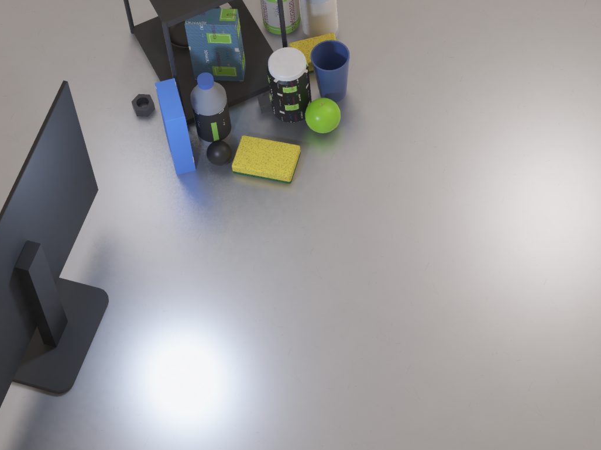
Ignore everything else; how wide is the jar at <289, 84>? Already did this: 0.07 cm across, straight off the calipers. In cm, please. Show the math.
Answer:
0.07 cm can't be right, so I'll go by the picture.
Depth: about 347.7 cm
Edge pixels: (269, 87), (309, 83)
Size in pixels = sqrt((309 - 269)^2 + (87 - 83)^2) = 40 px
Focal length: about 1880 px
Actual size = depth * size in pixels / focal length = 347.7 * 40 / 1880 = 7.4 cm
